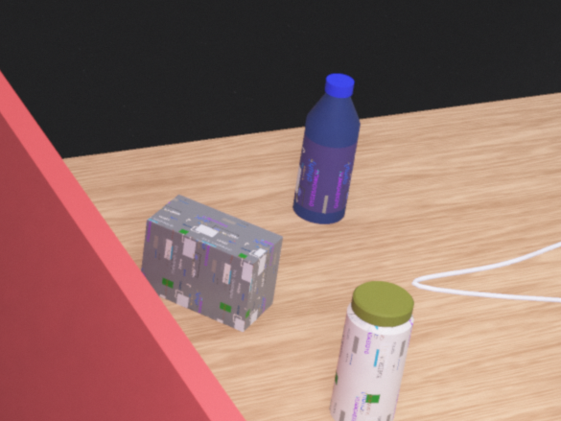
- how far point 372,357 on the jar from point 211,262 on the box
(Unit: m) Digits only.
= 0.23
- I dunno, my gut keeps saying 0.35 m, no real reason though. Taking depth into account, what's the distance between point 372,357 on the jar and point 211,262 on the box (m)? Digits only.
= 0.23
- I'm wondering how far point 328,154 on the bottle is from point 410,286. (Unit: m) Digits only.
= 0.17
